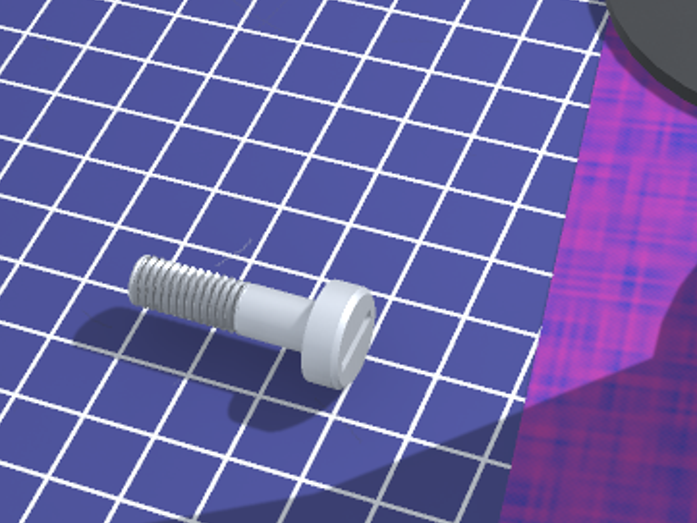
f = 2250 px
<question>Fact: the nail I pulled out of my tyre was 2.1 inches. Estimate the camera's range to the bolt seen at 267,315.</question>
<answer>Approx. 15.9 inches</answer>
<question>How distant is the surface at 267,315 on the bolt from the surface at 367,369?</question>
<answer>Approx. 0.9 inches</answer>
